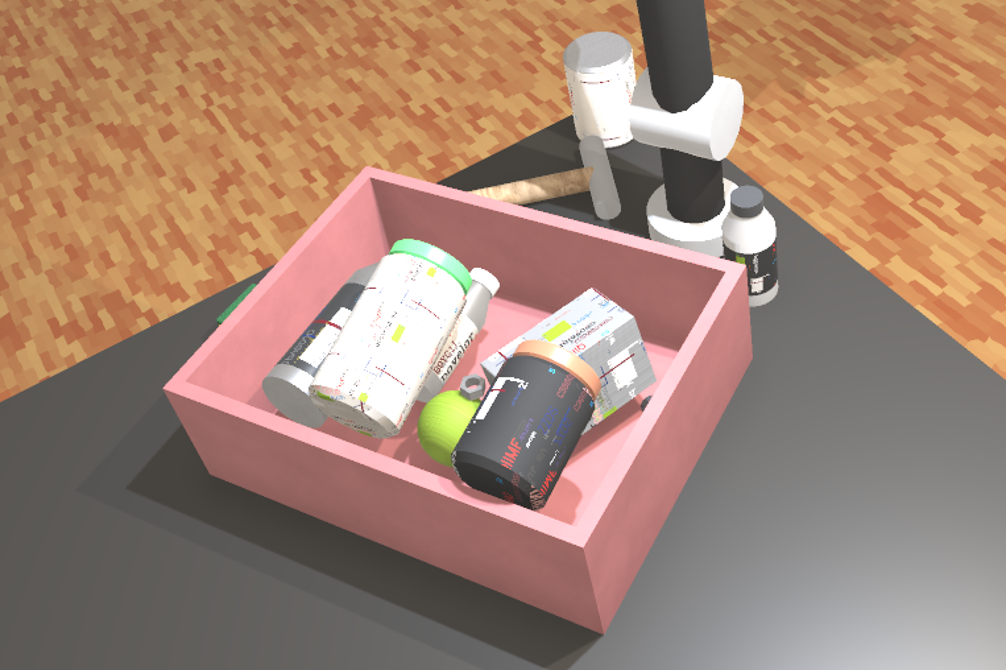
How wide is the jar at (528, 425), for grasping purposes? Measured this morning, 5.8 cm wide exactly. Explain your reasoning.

True span = 5.8 cm (your figure)
There's nothing to calculate: the width is 5.8 cm.
